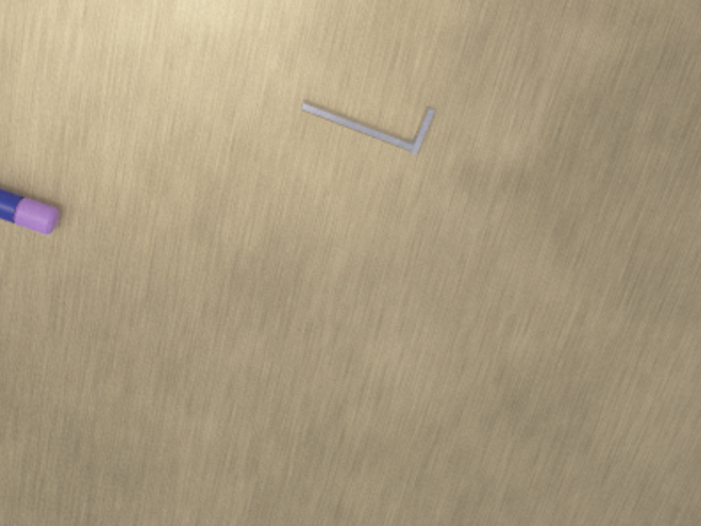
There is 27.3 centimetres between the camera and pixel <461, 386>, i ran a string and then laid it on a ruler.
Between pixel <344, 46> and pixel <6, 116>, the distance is 9.2 centimetres.
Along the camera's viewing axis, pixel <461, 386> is 27.3 centimetres out.
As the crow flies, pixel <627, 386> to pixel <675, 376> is 1.4 centimetres.
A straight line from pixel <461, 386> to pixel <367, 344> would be 3.1 centimetres long.
